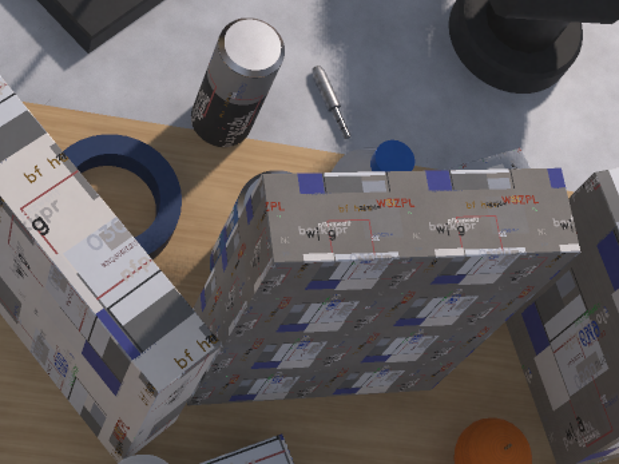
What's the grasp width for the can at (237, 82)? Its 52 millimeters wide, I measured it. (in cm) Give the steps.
Real size ≈ 5.2 cm (from the question)
So the width is 5.2 cm.
